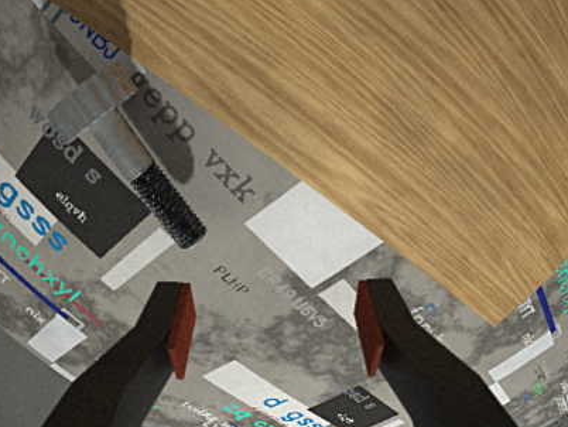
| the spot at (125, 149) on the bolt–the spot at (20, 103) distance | 7.6 cm |
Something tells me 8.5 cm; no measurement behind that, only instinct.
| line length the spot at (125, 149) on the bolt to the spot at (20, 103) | 7.6 cm |
